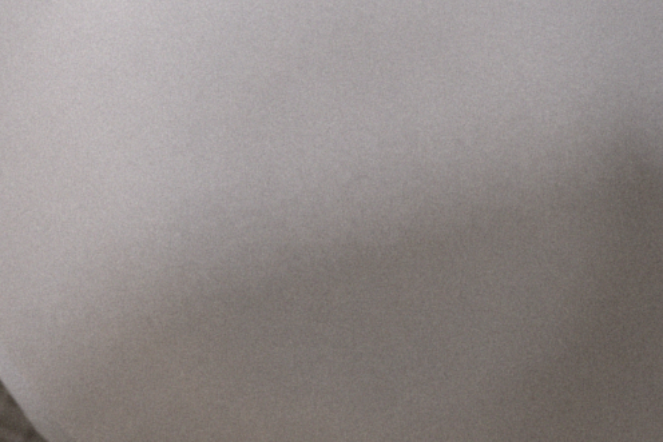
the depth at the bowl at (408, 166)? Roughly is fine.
around 39 cm
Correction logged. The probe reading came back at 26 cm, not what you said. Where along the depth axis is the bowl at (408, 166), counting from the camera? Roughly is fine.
26 cm
